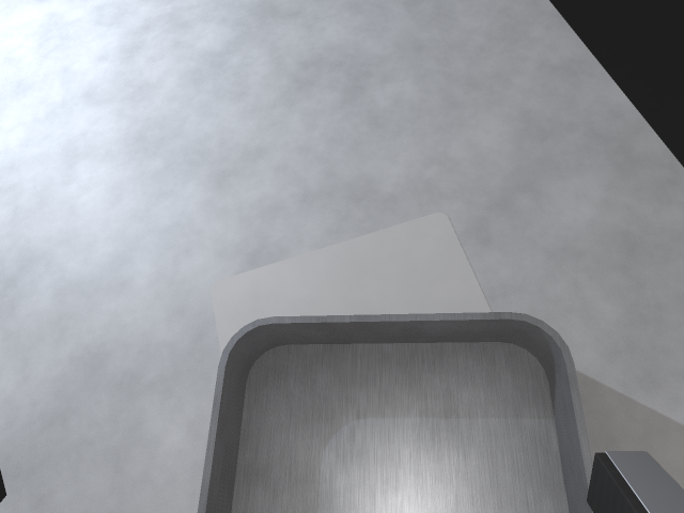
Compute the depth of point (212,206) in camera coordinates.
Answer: about 20 inches
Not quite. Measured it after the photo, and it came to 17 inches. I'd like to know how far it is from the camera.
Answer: 17 inches
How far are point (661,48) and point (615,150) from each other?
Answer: about 43 inches
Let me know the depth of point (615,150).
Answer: about 16 inches
